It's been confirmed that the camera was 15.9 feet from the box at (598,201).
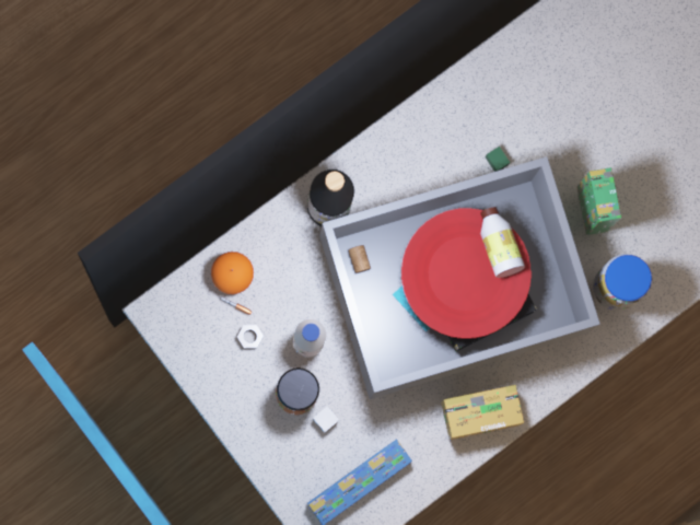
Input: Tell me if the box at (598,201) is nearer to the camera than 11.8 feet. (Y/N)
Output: N
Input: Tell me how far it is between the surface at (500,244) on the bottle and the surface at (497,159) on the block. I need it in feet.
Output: 0.7 feet
